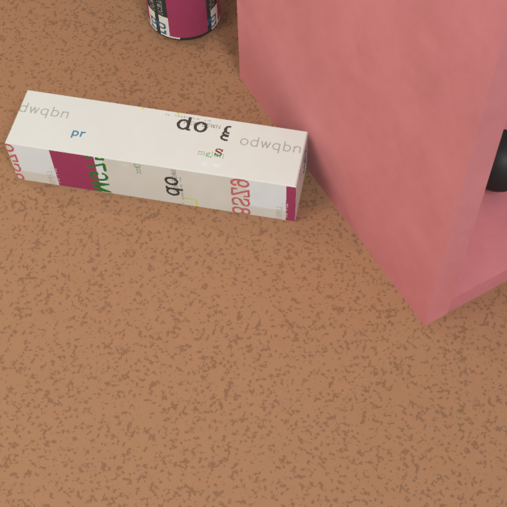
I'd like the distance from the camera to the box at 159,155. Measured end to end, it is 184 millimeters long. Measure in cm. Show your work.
Real span = 18.4 cm, as given
Endpoints: (10, 131), (304, 177)
Span in pixels = sqrt((304 - 10)^2 + (177 - 131)^2) = 298 px
Focal length ≈ 980 px
Depth = focal length * real span / span in pixels = 980 * 18.4 / 298 = 60.5 cm
